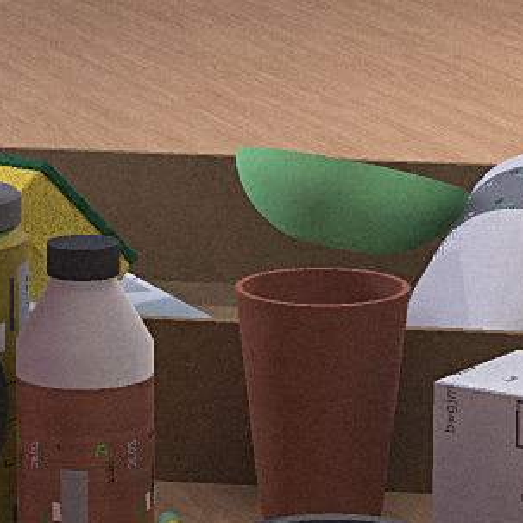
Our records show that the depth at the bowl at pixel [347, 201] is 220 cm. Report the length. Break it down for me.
Depth ≈ 220.0 cm (your figure)
Opposite edges: (242, 184), (449, 225)
Span in the image = √((449 - 242)² + (225 - 184)²) = 211 px
Focal length ≈ 3590 px
True span = depth · span in the image / focal length = 220.0 · 211 / 3590 = 12.9 cm
